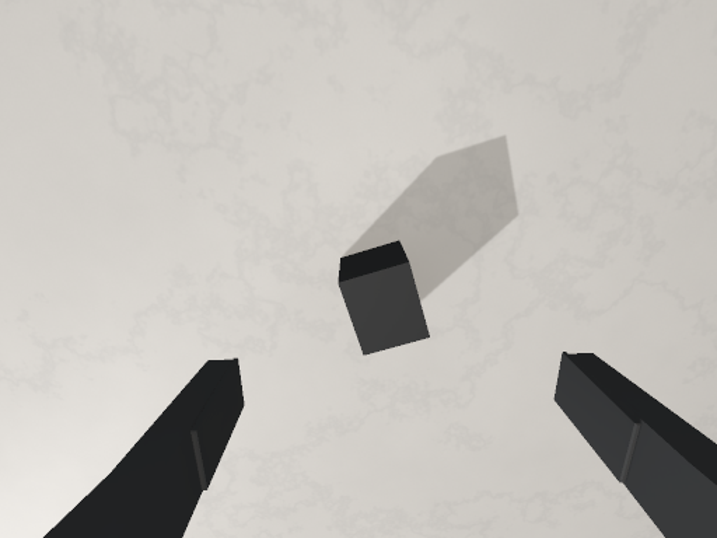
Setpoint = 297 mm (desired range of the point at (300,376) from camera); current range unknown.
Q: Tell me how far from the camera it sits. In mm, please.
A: Roughly 181 mm.
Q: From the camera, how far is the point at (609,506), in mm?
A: I'd estimate 215 mm.
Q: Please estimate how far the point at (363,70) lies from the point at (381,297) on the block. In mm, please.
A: Just about 85 mm.
